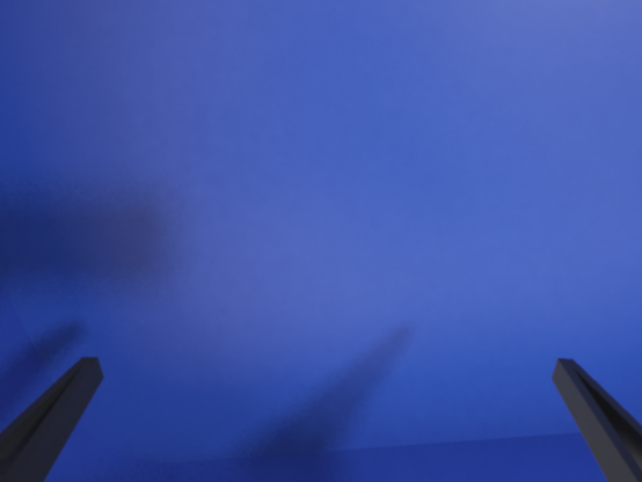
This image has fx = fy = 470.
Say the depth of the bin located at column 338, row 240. 0.145 m.
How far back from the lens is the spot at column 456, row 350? 0.161 m.
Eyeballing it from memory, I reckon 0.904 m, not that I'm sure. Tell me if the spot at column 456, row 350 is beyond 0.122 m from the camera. Yes.
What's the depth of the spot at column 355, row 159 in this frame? 0.134 m.
